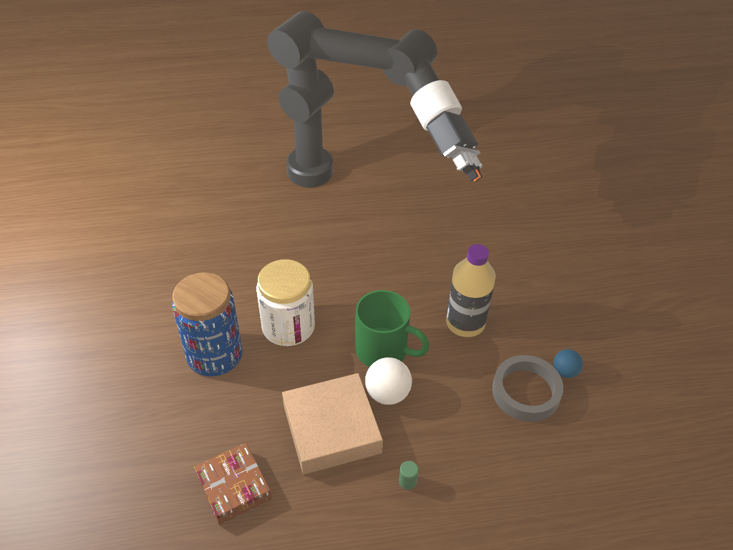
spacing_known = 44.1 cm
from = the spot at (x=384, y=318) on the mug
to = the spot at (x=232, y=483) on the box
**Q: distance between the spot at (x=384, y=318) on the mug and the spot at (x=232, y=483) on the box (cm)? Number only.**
44.1

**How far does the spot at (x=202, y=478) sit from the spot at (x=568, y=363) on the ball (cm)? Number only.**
69.9

